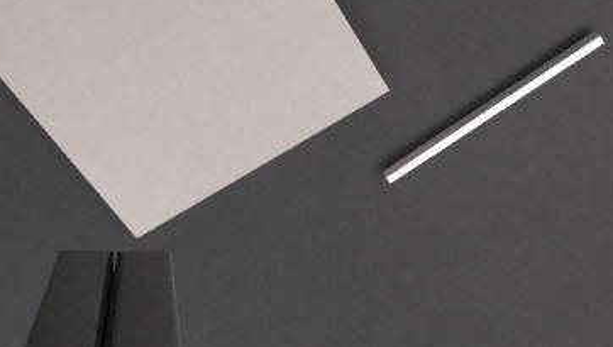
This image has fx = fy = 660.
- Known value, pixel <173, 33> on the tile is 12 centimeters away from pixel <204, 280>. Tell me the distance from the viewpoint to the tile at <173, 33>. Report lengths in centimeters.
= 23.8
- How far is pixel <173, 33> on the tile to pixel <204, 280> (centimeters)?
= 12
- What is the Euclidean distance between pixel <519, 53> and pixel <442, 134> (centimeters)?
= 4.3
